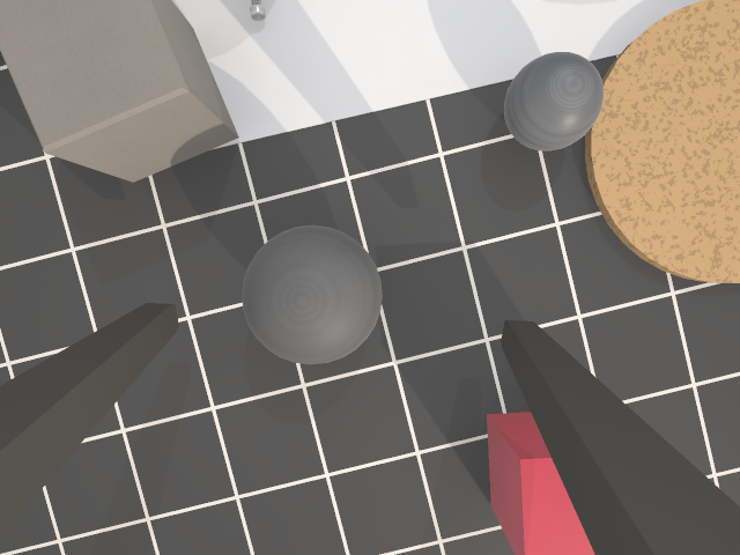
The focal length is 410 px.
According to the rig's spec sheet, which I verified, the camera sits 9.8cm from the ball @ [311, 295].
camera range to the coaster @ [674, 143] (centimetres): 13
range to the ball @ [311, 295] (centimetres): 9.8
